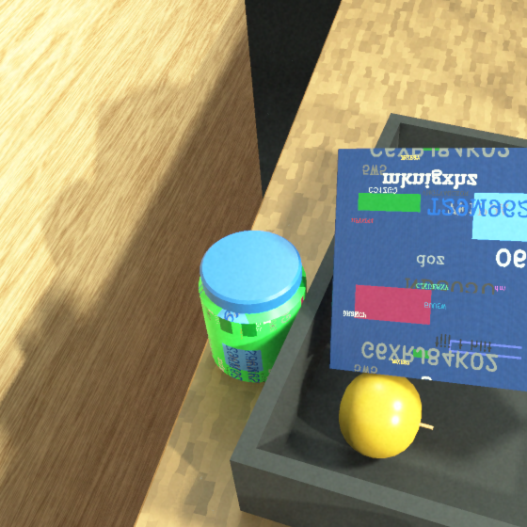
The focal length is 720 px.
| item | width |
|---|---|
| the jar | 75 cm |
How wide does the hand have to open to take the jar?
I think there's been a mix-up: it looks like 75 mm, not 75 cm.
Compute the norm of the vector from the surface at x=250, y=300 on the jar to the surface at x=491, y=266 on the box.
171 mm
